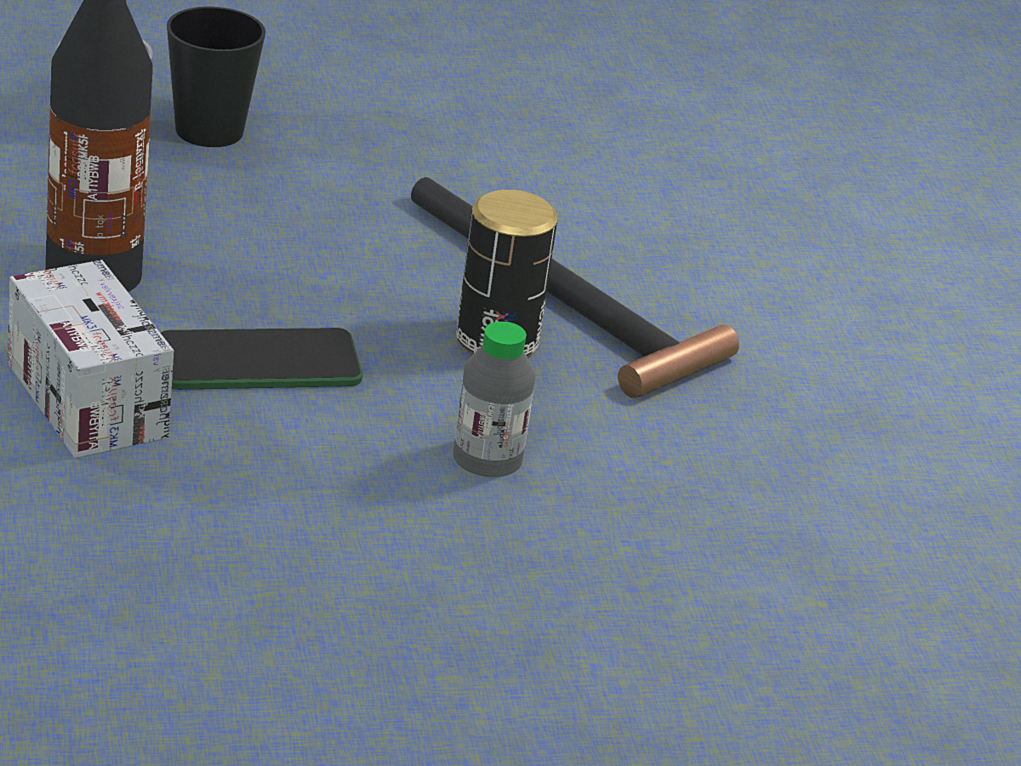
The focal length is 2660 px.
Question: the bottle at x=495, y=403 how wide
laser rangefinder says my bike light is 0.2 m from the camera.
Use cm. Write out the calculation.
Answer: Distance from the camera ≈ 192.3 cm
Edge pixels: (460, 394), (531, 404)
Size in the image = √((531 − 460)² + (404 − 394)²) = 72 px
Physical size = distance from the camera × size in the image ÷ focal length = 192.3 × 72 ÷ 2660 = 5.2 cm
